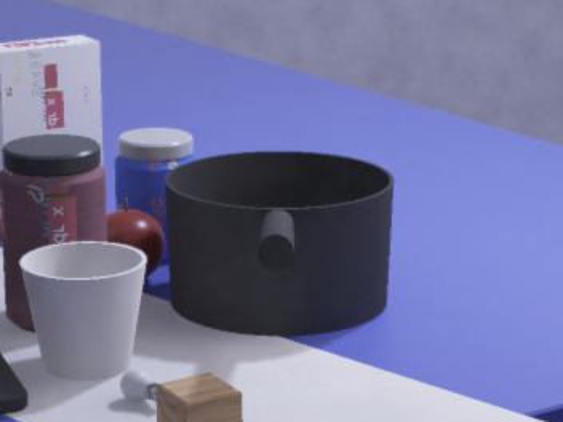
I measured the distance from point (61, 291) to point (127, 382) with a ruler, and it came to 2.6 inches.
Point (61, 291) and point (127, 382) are 2.6 inches apart.
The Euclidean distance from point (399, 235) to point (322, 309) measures 9.2 inches.
